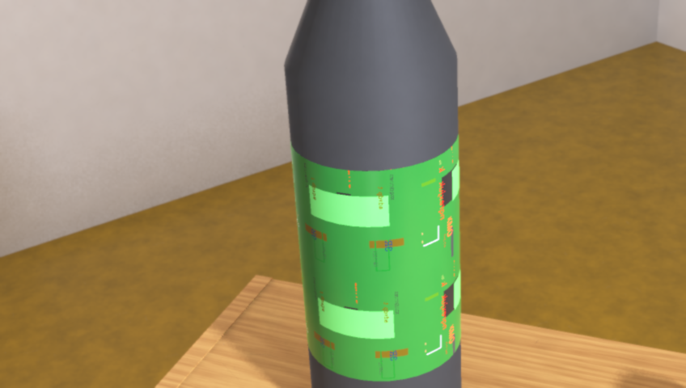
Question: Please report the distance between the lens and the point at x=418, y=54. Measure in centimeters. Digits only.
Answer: 48.7

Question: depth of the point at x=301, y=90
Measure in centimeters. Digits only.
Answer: 49.8

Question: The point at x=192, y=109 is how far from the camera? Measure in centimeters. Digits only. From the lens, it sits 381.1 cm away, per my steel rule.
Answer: 381.1

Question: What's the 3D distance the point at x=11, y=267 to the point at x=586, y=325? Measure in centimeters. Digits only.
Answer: 171.3

